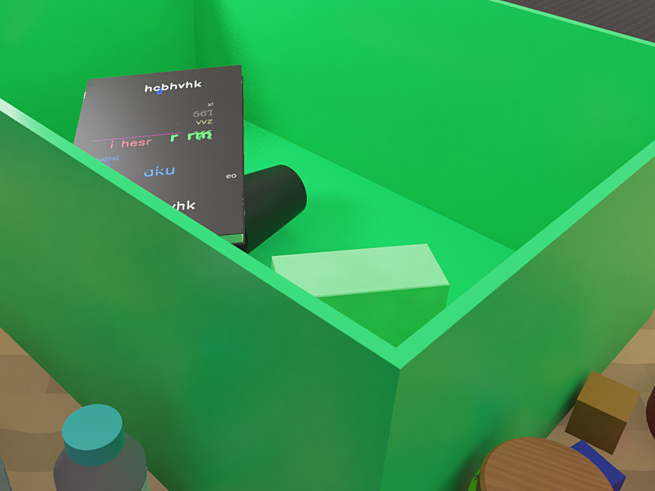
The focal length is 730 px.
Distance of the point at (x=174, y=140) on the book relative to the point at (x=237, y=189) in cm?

8.9cm

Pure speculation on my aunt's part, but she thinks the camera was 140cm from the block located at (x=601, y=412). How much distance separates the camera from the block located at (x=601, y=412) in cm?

49.4cm

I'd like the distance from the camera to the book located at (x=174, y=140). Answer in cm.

63.7cm

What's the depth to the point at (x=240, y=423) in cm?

35.3cm

